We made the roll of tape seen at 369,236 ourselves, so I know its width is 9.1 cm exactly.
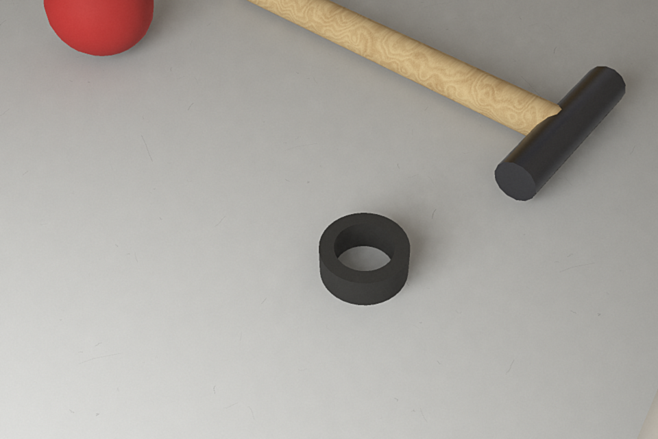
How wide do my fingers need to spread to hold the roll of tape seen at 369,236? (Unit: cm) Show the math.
Actual span = 9.1 cm (your figure)
No estimate is needed, so the answer is 9.1 cm.
